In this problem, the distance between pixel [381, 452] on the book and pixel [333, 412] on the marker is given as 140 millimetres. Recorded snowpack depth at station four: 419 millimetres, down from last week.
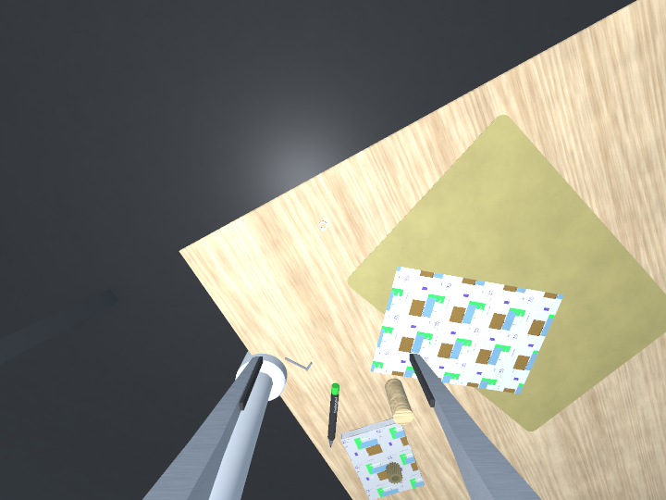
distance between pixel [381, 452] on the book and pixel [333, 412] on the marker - 140 millimetres
